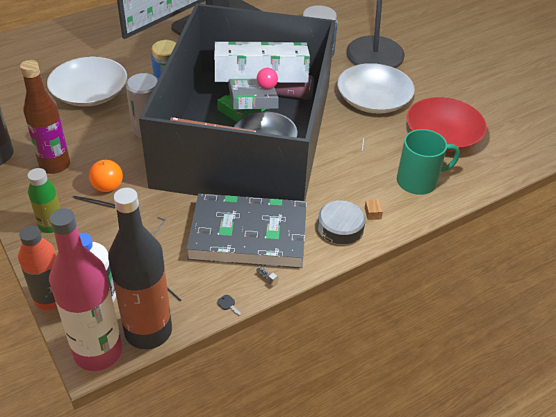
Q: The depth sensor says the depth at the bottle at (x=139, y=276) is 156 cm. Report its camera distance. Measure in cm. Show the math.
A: Depth = 156.0 cm (given)
No estimate is needed, so the answer is 156.0 cm.
